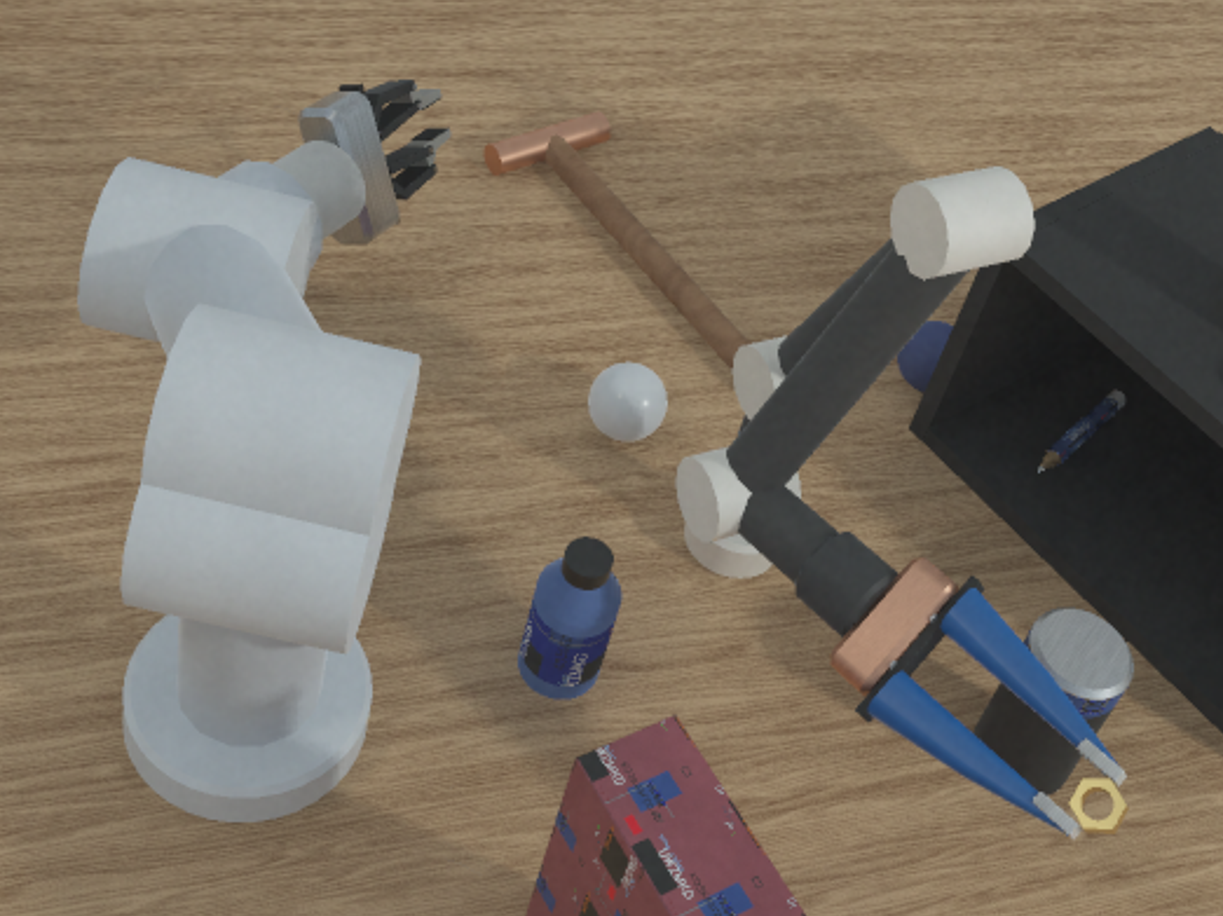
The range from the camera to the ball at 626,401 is 1.3 metres.
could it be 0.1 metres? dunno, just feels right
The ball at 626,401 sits 1.3 metres from the camera.
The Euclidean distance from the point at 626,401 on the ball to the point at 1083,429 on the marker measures 0.4 metres.
